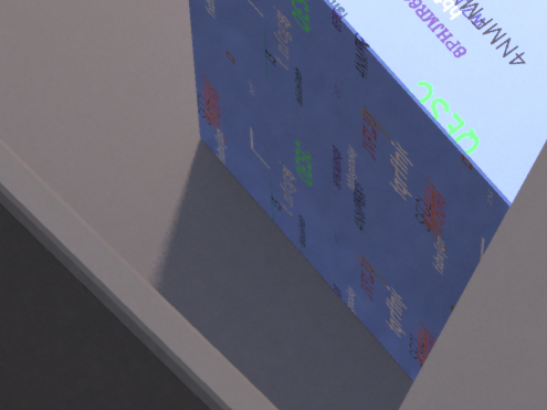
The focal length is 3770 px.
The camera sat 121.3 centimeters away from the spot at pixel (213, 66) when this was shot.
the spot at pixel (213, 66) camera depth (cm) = 121.3
